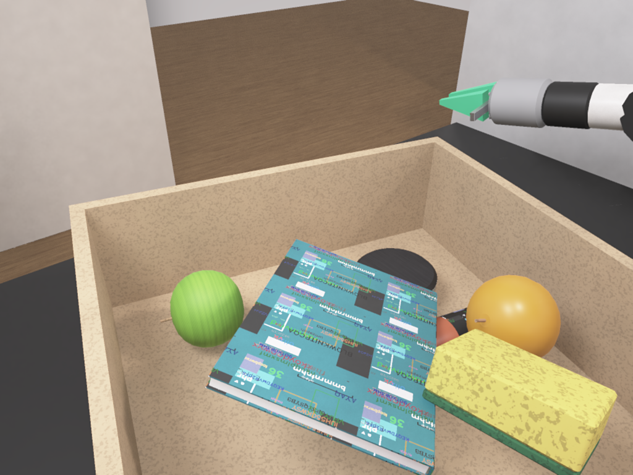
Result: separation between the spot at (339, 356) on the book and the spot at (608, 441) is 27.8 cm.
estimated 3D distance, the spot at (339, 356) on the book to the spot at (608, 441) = 27.8 cm
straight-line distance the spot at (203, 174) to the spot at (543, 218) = 220.1 cm
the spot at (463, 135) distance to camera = 109.3 cm
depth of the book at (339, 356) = 42.4 cm
